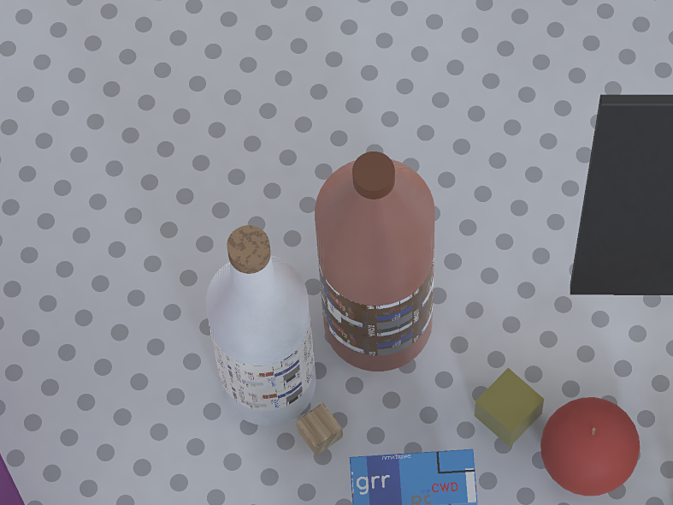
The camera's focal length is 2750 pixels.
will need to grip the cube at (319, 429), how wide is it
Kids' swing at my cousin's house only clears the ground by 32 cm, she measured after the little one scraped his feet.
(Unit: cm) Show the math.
Depth ≈ 216.4 cm
Endpoints: (304, 439), (333, 418)
Span in pixels = √((333 - 304)² + (439 - 418)²) = 36 px
Actual span = depth × span in pixels / focal length = 216.4 × 36 / 2750 = 2.8 cm
